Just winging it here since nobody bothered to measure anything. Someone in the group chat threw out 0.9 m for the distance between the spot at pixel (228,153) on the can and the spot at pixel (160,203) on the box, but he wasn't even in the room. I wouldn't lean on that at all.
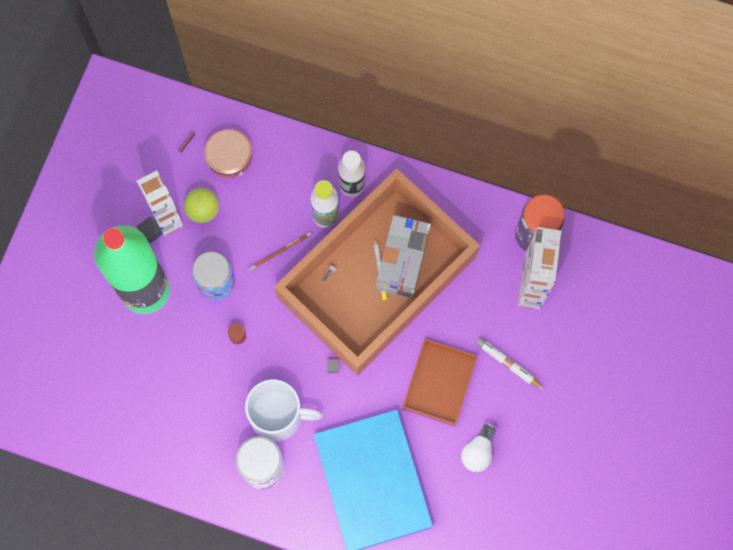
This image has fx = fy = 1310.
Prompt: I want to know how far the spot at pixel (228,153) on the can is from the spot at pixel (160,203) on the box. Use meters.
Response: 0.2 m

